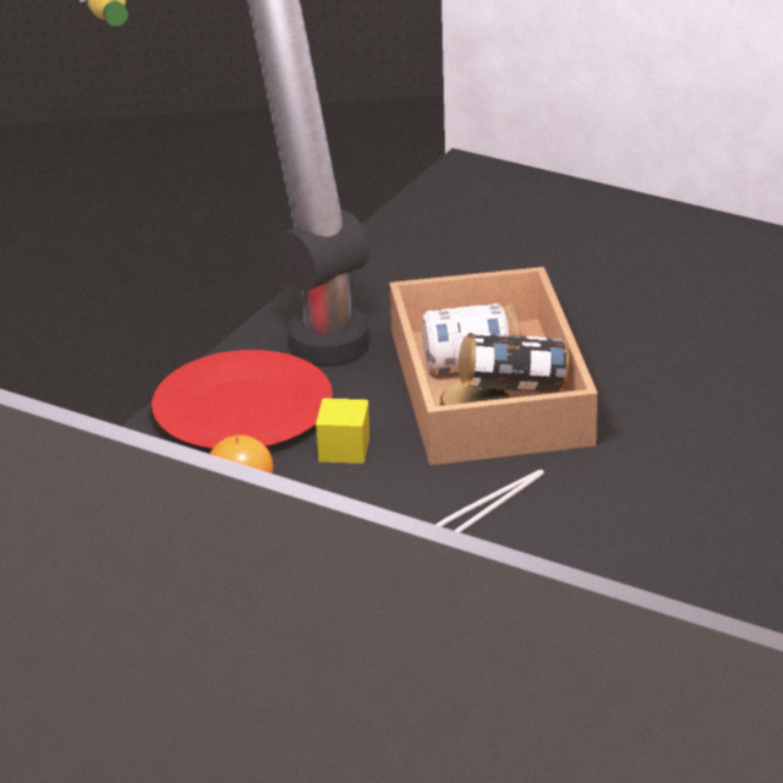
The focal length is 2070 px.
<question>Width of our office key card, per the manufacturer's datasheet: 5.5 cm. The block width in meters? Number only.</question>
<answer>0.06</answer>
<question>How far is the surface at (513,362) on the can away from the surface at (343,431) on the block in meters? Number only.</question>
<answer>0.22</answer>
